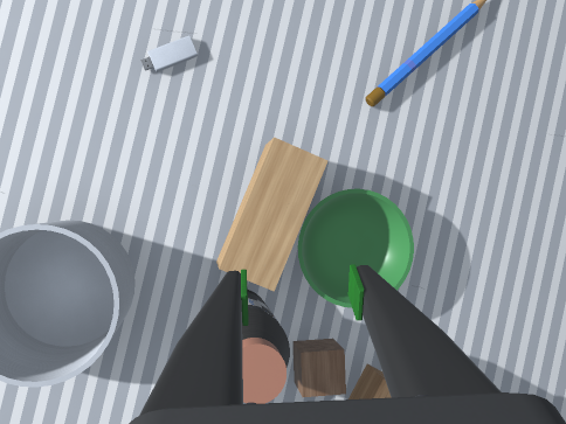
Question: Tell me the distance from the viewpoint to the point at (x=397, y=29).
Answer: 15.8 inches.

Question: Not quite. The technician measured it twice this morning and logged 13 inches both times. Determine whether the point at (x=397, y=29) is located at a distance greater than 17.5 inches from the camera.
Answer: No.

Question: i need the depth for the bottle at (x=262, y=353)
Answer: 8.5 inches.

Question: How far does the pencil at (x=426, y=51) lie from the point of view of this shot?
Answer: 12.8 inches.

